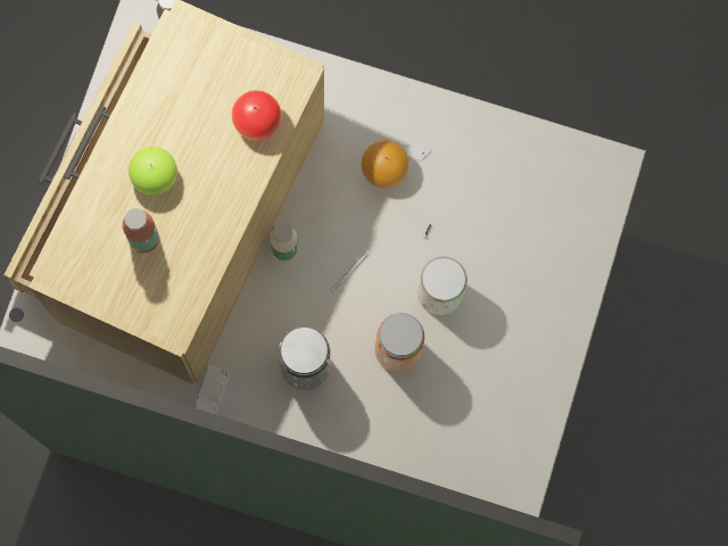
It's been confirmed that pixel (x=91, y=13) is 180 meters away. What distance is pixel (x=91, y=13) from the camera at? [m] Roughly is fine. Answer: I think there's been a mix-up: it looks like 3.9 meters, not 180 meters.
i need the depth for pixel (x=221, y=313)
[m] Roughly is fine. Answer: Approximately 2.8 meters.
